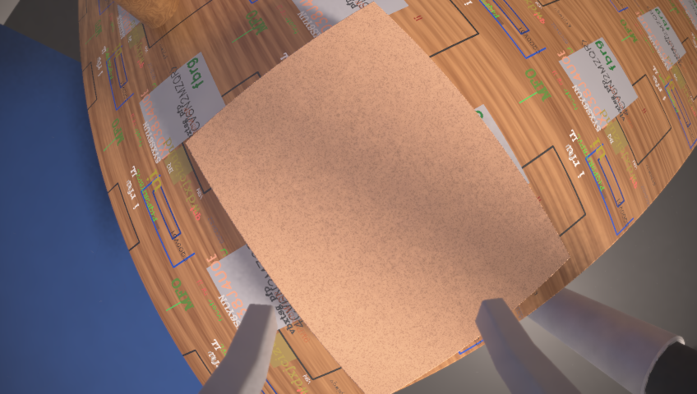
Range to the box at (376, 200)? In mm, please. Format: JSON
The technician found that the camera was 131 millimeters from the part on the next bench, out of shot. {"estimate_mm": 178}
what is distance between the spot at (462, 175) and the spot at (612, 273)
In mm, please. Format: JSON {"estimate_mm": 1531}
